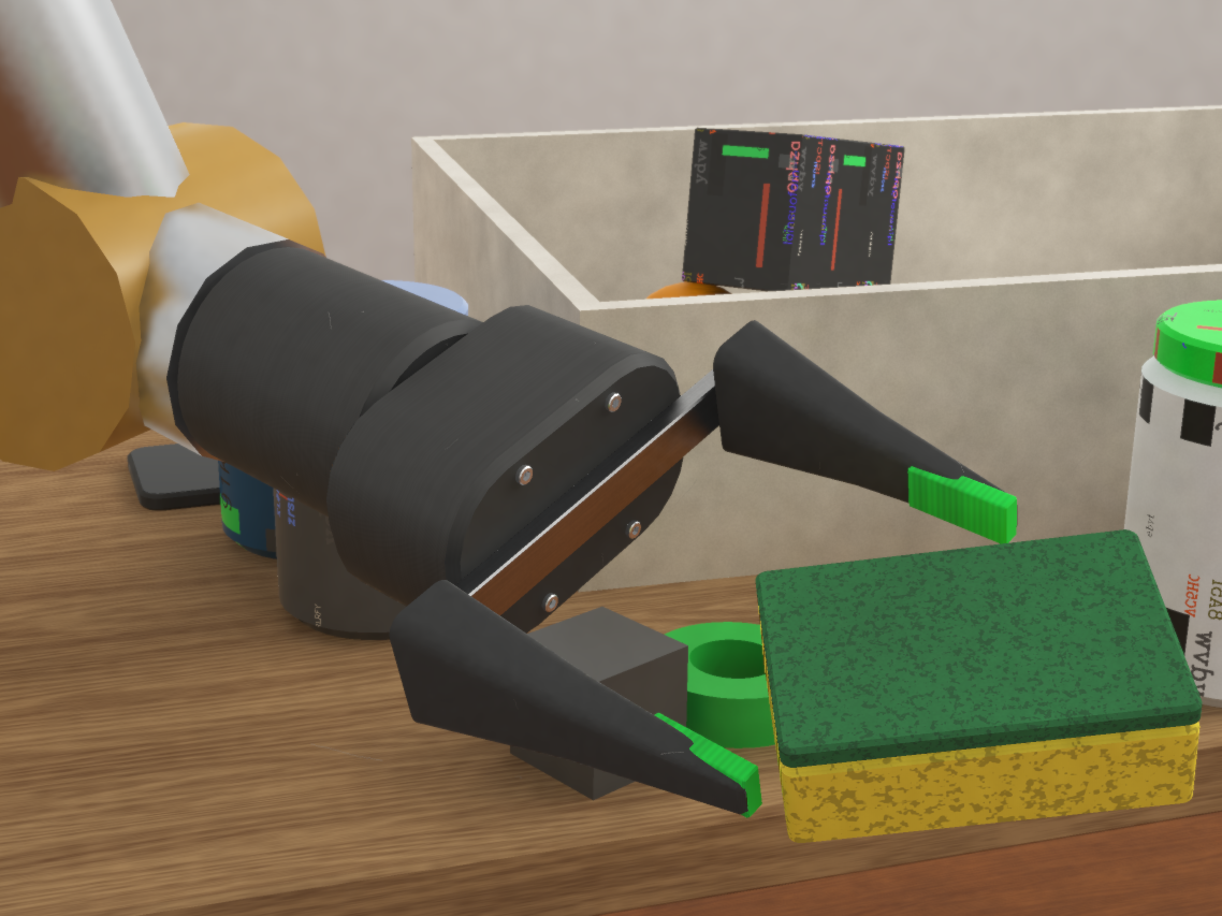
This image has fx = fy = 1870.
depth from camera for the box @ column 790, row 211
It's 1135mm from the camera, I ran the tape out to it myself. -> 1135mm
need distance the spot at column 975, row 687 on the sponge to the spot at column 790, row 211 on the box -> 676mm
